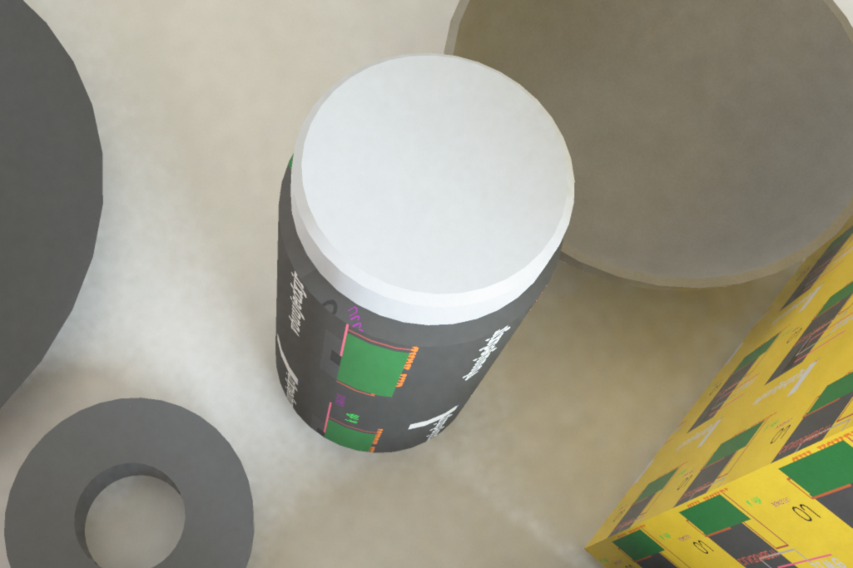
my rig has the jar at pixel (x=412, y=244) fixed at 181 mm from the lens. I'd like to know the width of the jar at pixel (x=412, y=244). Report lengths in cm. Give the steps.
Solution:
Depth ≈ 18.1 cm (your figure)
Opposite edges: (279, 210), (538, 296)
Size in the image = √((538 − 279)² + (296 − 210)²) = 273 px
Focal length ≈ 1050 px
True size = depth × size in the image / focal length = 18.1 × 273 / 1050 = 4.7 cm
